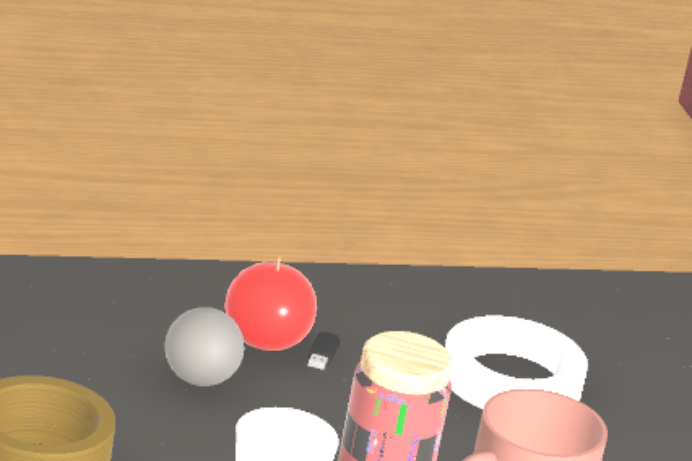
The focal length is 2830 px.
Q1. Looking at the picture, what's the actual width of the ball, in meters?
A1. My estimate is 0.05 m.

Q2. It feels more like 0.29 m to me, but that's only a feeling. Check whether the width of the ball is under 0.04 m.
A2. No

